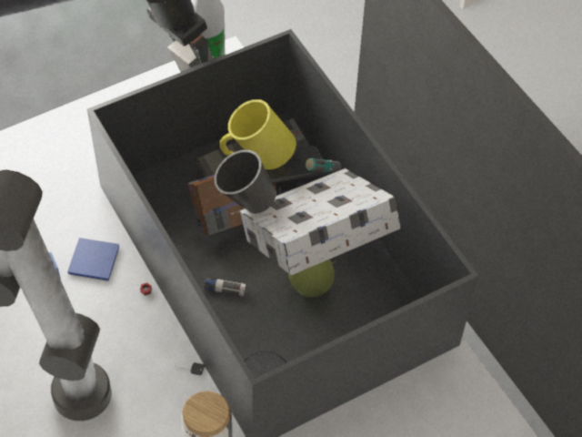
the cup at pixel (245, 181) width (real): 8 cm
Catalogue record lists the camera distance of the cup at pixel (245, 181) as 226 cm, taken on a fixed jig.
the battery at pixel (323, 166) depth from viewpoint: 233 cm
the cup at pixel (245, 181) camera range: 226 cm
